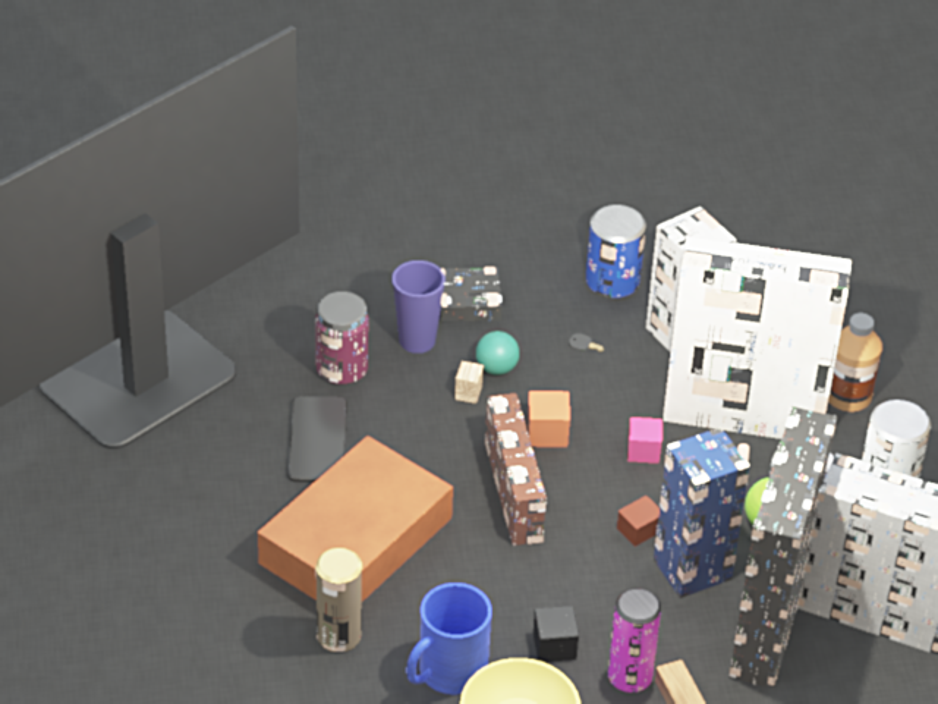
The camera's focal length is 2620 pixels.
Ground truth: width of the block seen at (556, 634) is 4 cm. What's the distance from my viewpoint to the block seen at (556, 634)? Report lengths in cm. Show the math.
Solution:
True size: about 4.0 cm (from the question)
Endpoints: (533, 636), (577, 632)
Size in pixels = sqrt((577 - 533)^2 + (636 - 632)^2) = 44 px
Distance = focal length * true size / size in pixels = 2620 * 4.0 / 44 = 238.2 cm
